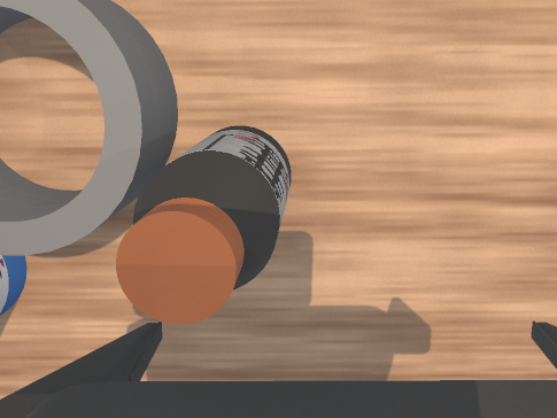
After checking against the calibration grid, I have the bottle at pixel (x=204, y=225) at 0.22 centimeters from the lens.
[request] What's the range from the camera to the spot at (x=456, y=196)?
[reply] 23.6 centimeters
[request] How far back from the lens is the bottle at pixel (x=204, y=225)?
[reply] About 13.2 centimeters, going by the photo. Is 0.22 centimeters a typo?
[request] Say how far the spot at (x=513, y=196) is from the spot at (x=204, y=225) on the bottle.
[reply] 16.1 centimeters
